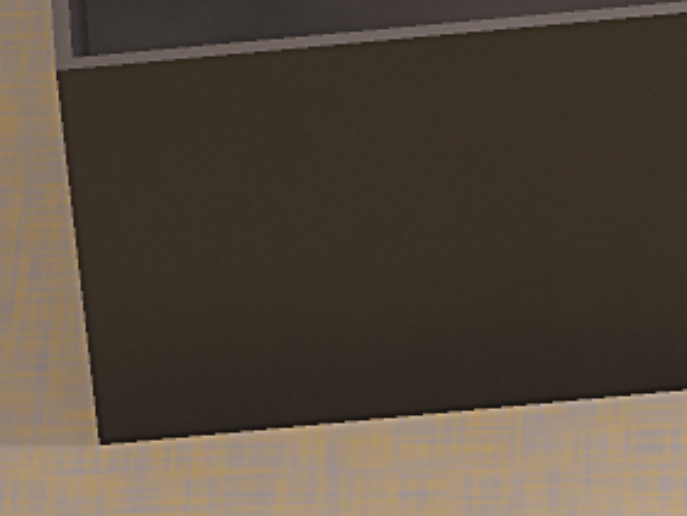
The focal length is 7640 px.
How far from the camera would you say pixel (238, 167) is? About 2.6 metres from the camera.
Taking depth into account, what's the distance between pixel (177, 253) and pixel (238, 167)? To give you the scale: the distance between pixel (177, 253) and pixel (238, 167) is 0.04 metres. It's 0.04 metres.
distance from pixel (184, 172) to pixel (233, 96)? 0.03 metres
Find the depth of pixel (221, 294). The camera is 2.47 metres from pixel (221, 294).
